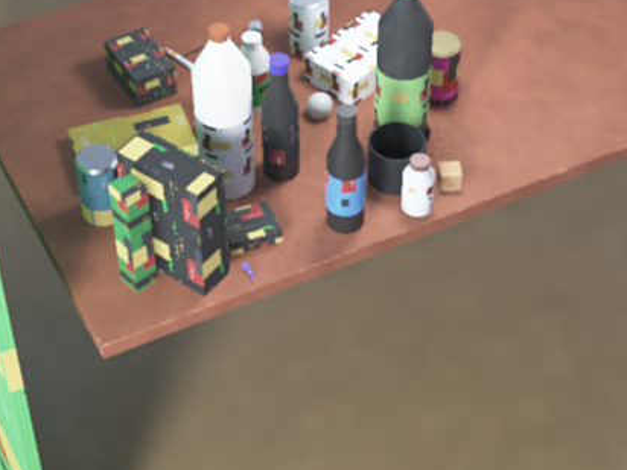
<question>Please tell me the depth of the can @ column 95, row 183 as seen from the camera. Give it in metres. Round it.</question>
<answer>2.4 m</answer>
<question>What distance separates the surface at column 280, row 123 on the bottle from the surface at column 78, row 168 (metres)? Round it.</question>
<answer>0.3 m</answer>
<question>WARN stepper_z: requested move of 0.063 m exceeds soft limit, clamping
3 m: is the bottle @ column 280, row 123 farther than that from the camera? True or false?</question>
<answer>false</answer>
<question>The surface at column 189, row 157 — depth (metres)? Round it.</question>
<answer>2.3 m</answer>
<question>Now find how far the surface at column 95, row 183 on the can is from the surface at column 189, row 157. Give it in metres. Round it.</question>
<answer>0.2 m</answer>
